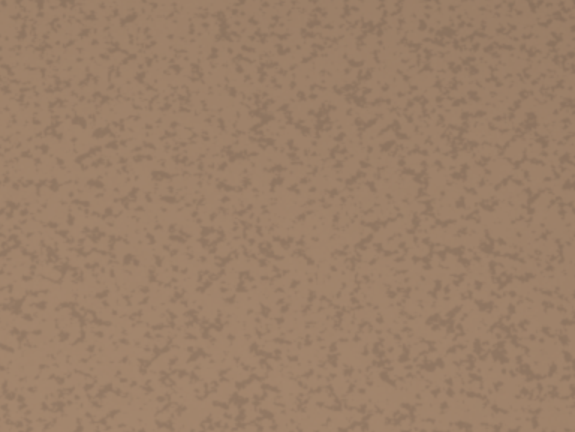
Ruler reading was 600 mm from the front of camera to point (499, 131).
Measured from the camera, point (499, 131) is 600 mm away.
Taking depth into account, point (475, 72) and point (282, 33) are 33 mm apart.
